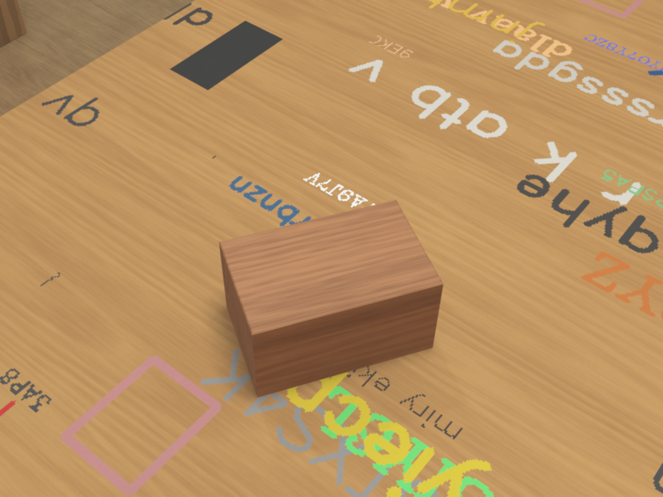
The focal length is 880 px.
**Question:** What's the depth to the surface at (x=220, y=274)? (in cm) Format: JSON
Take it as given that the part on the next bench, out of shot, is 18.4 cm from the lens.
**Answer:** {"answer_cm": 26.2}

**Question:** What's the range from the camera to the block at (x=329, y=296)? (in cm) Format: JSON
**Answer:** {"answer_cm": 22.1}

